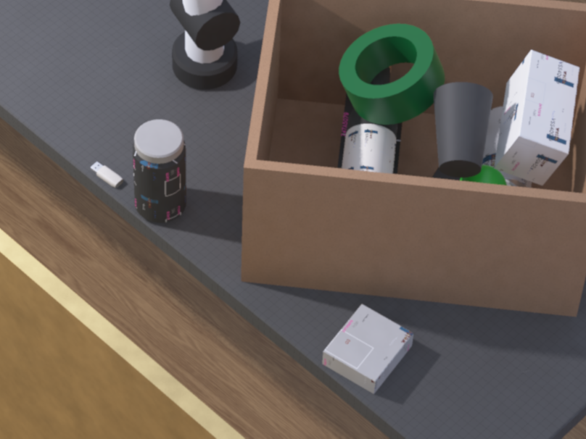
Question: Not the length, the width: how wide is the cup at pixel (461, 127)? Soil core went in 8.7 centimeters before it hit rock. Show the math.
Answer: Distance from the camera: about 256.3 cm
Edge pixels: (436, 129), (487, 129)
Apparent size = 487 - 436 = 51 px
Focal length: about 2230 px
Actual size = distance from the camera * apparent size / focal length = 256.3 * 51 / 2230 = 5.9 cm
